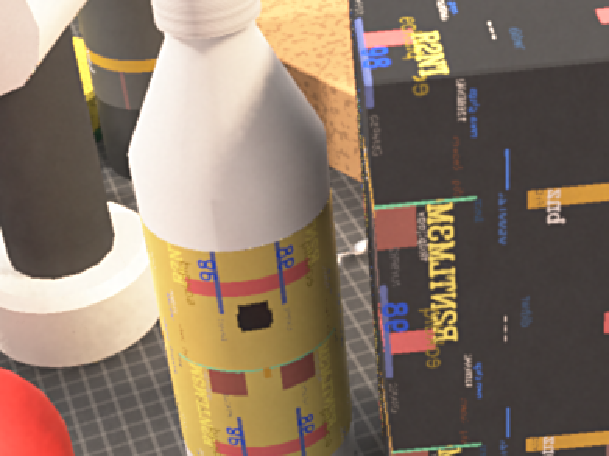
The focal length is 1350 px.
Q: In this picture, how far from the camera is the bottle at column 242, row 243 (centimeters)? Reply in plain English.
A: 39 cm.
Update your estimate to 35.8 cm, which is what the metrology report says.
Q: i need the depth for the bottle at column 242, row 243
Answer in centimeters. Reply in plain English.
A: The camera is 35.8 cm from the bottle at column 242, row 243.
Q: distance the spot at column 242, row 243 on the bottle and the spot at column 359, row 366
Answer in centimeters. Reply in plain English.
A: It comes to 12.4 cm.
